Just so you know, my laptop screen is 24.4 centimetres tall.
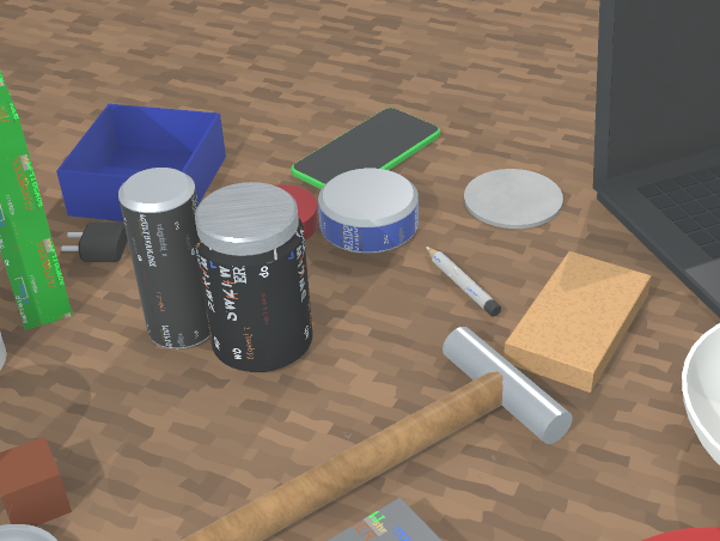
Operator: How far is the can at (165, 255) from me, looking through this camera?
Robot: 77.3 centimetres
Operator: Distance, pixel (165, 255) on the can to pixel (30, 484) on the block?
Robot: 18.2 centimetres
